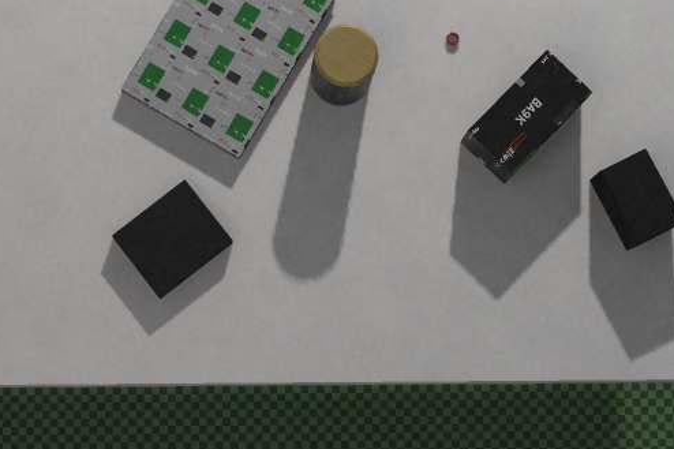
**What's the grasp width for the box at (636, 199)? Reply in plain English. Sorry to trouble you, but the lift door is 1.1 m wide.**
The width of the box at (636, 199) is 0.07 m.

